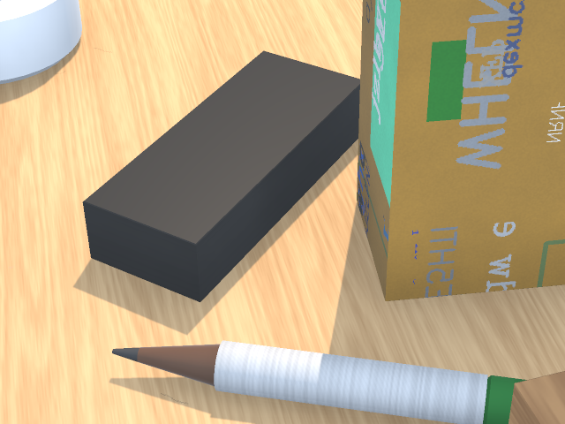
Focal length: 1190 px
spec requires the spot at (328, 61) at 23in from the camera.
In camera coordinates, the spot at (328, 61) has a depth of 20.3in.
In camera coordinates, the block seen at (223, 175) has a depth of 16in.
